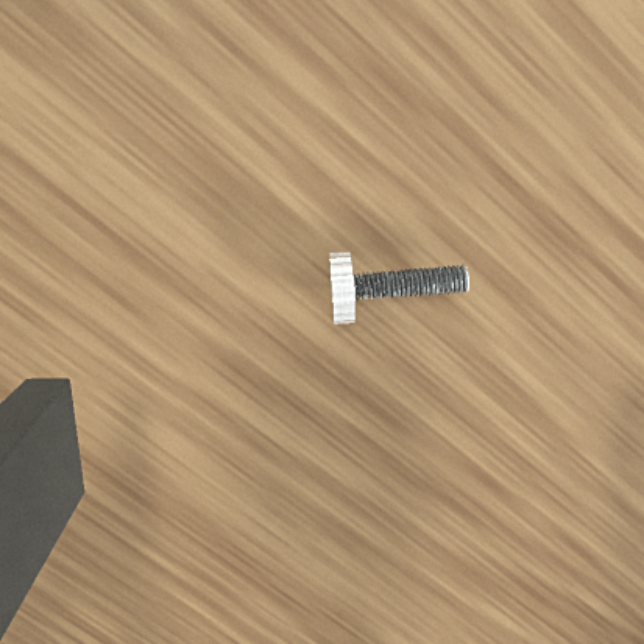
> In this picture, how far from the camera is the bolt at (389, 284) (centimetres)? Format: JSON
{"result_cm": 14.5}
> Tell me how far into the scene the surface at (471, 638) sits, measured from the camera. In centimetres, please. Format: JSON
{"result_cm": 18.6}
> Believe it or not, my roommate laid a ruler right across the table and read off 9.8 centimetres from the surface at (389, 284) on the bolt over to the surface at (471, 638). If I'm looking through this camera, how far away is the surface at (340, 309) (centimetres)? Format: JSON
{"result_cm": 14.3}
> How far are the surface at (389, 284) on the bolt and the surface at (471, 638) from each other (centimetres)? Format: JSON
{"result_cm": 9.8}
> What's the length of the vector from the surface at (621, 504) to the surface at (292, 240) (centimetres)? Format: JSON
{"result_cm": 10}
